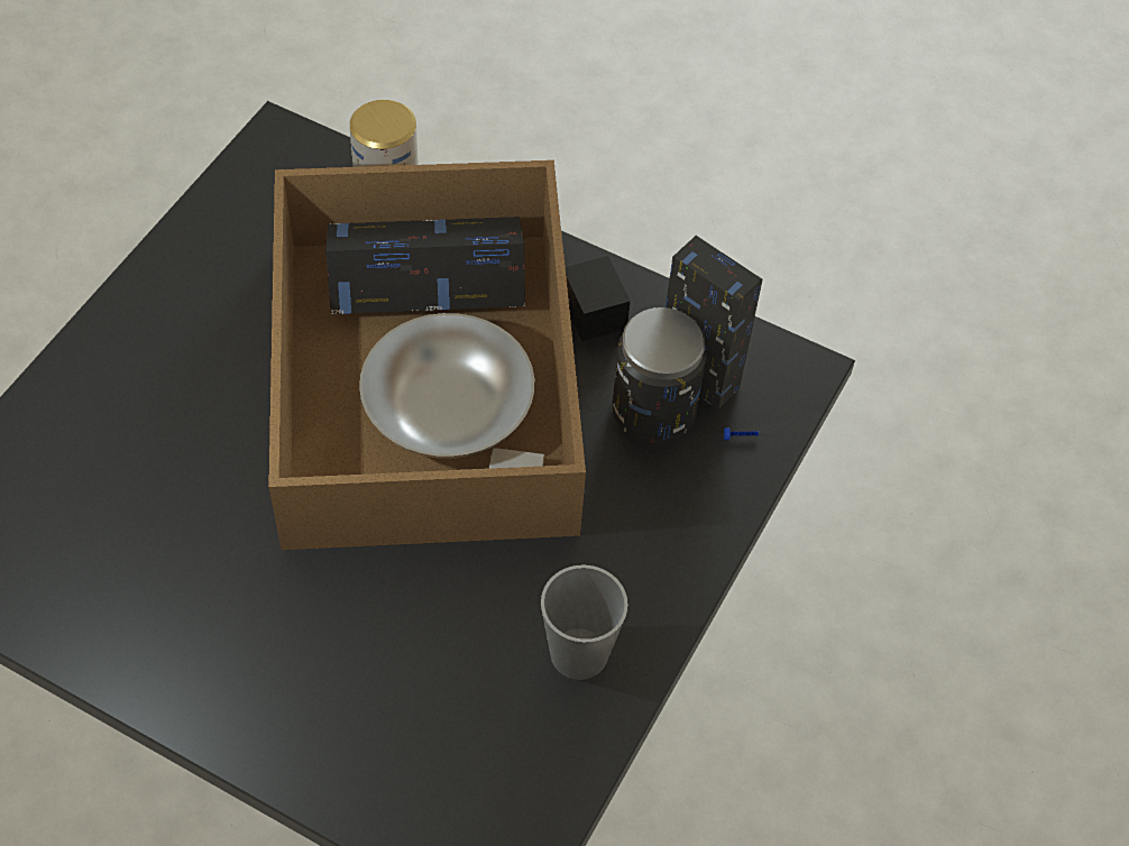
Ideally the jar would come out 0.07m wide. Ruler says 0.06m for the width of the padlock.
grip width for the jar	0.09m
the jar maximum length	0.14m
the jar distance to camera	1.7m
